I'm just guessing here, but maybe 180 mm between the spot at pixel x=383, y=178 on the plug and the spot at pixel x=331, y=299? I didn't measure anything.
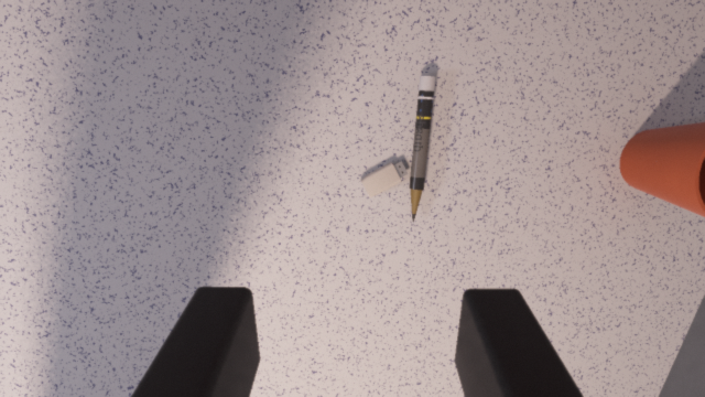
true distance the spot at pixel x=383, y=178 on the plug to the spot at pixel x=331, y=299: 136 mm
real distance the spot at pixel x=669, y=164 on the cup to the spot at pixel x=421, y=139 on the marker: 209 mm
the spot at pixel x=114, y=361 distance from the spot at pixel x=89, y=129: 227 mm
